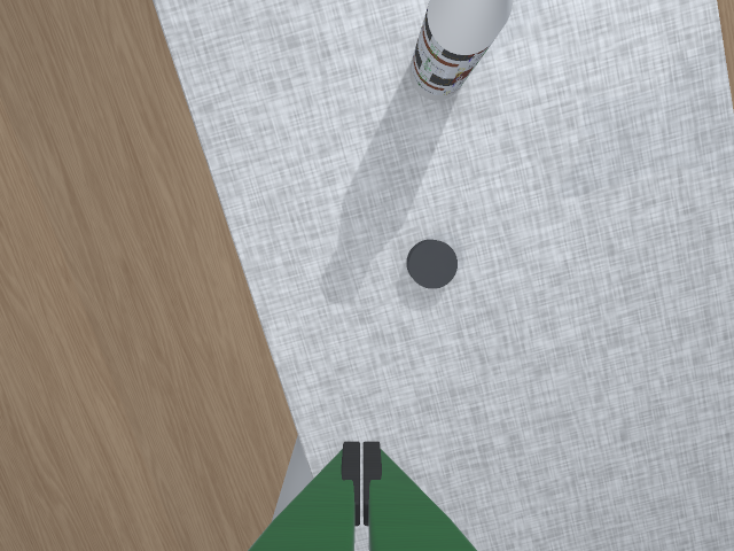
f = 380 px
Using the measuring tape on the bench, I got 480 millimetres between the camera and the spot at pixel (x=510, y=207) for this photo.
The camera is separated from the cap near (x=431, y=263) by 462 millimetres.
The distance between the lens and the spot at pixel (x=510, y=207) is 480 millimetres.
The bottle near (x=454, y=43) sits 321 millimetres from the camera.
